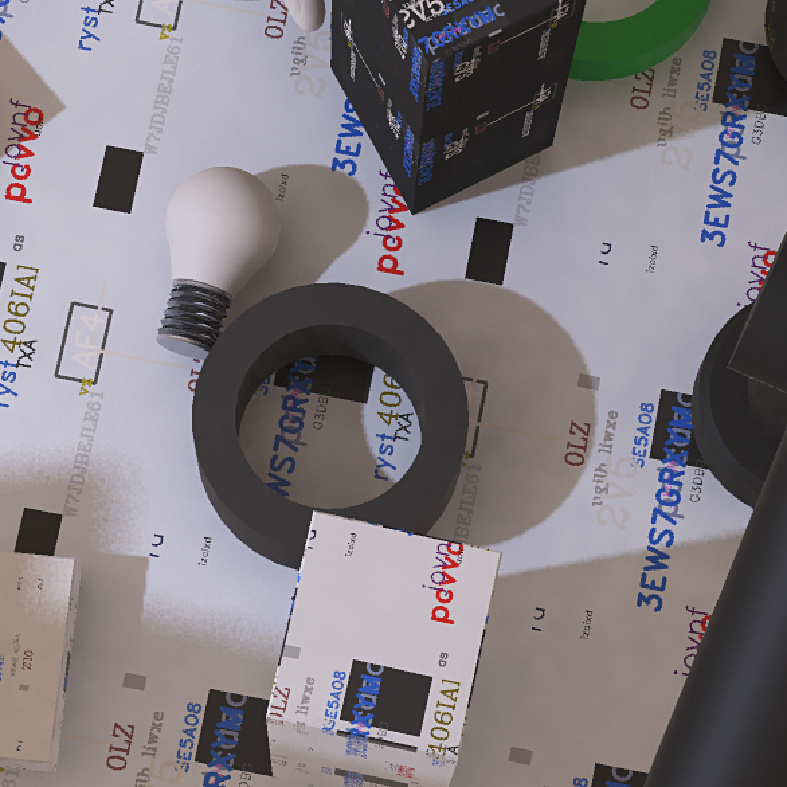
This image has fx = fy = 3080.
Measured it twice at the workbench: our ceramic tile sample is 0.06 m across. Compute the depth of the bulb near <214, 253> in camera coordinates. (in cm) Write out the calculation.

Real size ~ 3.7 cm
Edges: (170, 259), (261, 266)
Size in pixels = sqrt((261 - 170)**2 + (266 - 259)**2) = 91 px
Depth = focal length * real size / size in pixels = 3080 * 3.7 / 91 = 125.2 cm
